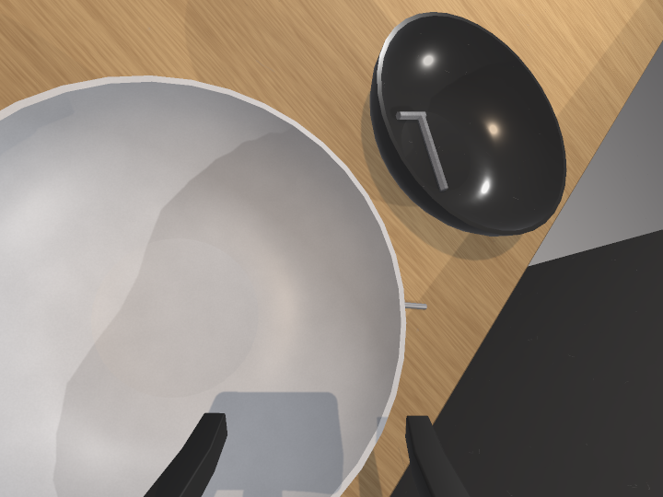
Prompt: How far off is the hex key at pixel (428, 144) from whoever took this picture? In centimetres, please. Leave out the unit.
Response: 31.5

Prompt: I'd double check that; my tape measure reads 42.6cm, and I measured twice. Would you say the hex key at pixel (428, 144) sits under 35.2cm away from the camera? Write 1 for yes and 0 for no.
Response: 0

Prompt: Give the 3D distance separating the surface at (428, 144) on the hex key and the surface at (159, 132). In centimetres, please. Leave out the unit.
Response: 25.8

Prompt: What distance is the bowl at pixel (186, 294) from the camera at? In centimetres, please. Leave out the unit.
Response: 29.4

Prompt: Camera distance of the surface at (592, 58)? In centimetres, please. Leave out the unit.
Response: 64.8

